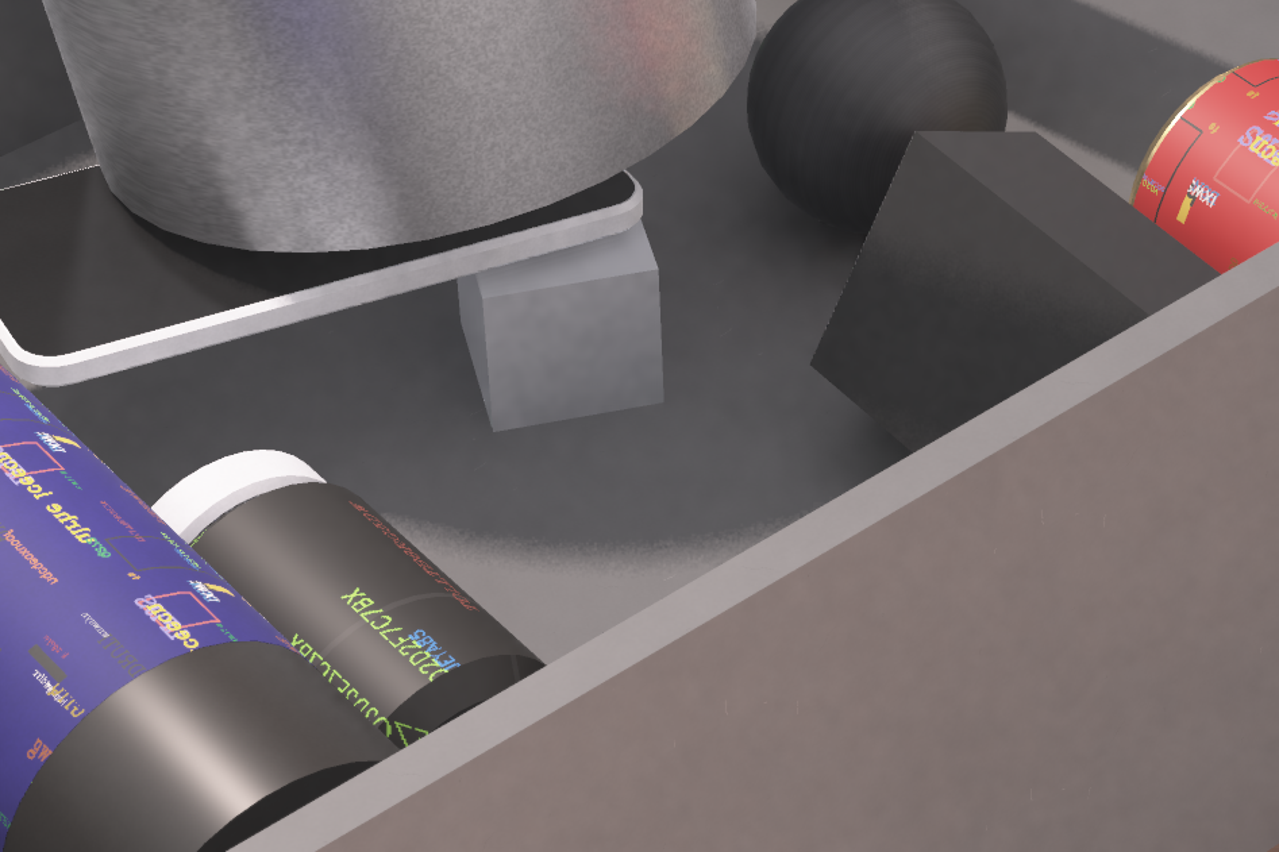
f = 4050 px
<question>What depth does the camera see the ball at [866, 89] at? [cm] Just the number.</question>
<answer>100.2</answer>
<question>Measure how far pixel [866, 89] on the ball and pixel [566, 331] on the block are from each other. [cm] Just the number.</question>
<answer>9.8</answer>
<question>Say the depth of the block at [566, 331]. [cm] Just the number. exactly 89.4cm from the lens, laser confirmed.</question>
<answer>89.4</answer>
